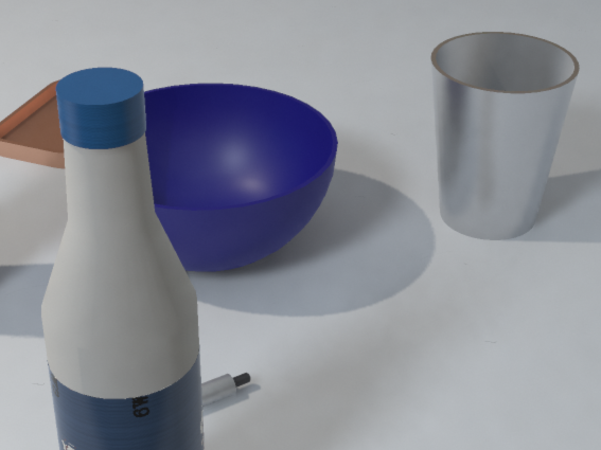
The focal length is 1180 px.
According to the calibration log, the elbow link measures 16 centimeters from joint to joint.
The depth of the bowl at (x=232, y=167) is 78.5 centimeters.
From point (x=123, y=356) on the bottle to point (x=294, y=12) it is 67.7 centimeters.
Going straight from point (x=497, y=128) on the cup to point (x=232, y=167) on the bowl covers 18.5 centimeters.
